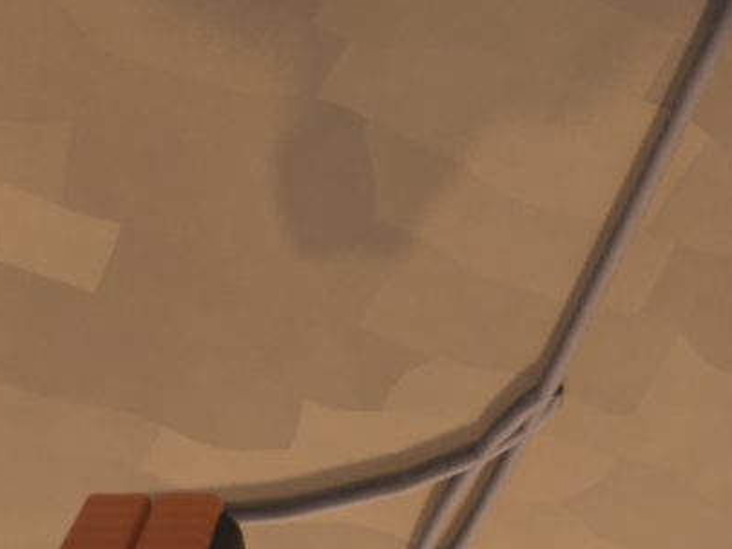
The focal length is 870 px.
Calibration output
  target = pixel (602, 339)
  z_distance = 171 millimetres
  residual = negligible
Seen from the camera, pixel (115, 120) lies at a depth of 155 millimetres.
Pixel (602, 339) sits 171 millimetres from the camera.
